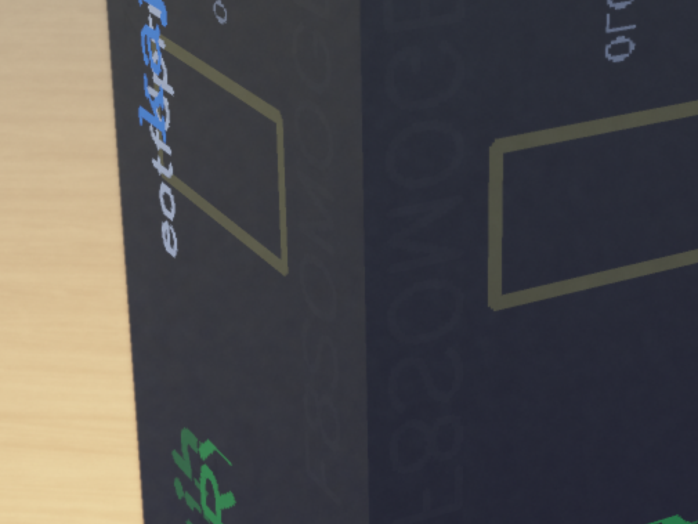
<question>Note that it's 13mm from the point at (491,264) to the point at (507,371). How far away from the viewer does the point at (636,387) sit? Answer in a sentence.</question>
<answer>That's 214mm.</answer>
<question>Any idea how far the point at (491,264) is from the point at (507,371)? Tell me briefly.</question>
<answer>13mm, going by the figure you gave.</answer>
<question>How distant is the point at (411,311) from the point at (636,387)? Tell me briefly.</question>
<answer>33mm</answer>
